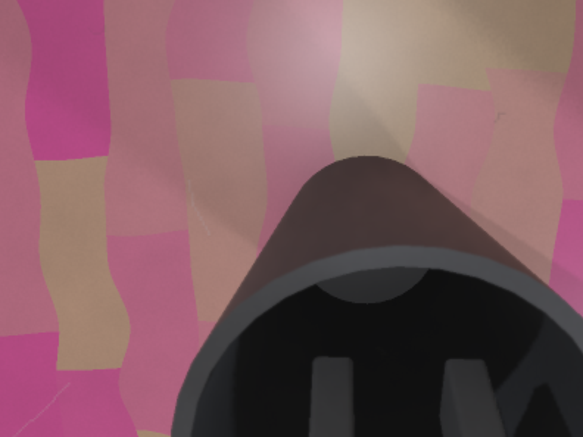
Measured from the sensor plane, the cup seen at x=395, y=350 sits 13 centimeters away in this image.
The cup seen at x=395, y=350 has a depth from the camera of 13 centimeters.
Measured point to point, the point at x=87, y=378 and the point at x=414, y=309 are 7.9 centimeters apart.
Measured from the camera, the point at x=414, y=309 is 13.9 centimeters away.
